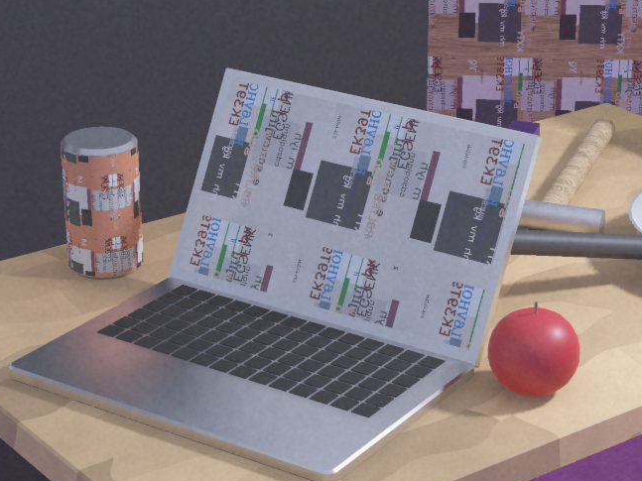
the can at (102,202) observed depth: 1.6 m.
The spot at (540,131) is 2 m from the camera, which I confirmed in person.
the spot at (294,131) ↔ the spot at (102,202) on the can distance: 0.18 m.
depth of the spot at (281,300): 1.56 m.
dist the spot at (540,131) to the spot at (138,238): 0.55 m.
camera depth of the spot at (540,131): 2 m.
